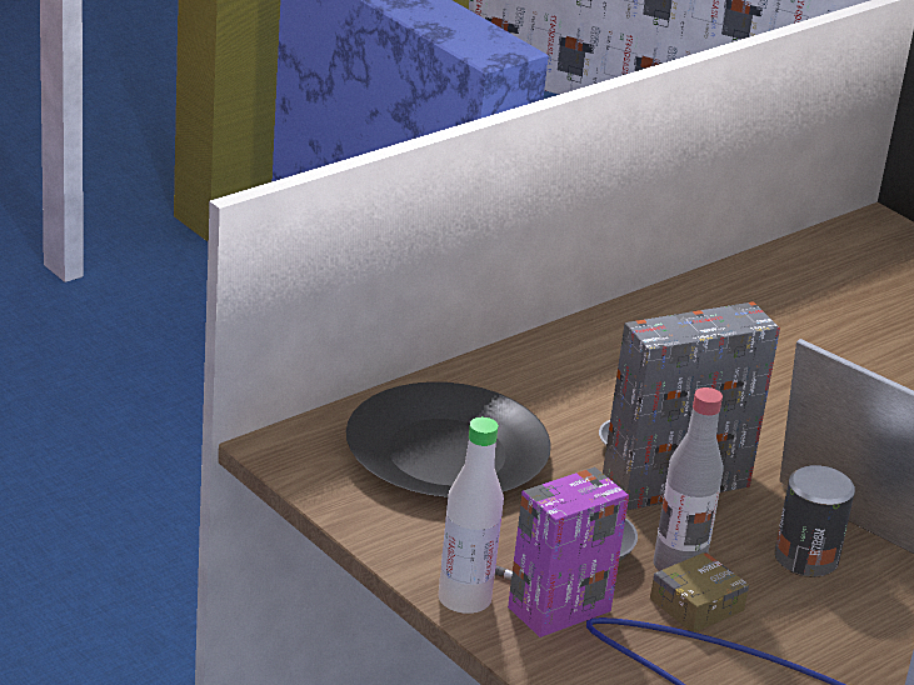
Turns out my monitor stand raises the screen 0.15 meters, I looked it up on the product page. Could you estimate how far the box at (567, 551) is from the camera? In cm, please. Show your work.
True span: about 11.6 cm
Endpoints: (515, 545), (618, 558)
Apparent span = sqrt((618 - 515)^2 + (558 - 545)^2) = 104 px
Focal length: about 2410 px
Distance from the camera = focal length * true span / apparent span = 2410 * 11.6 / 104 = 268.8 cm
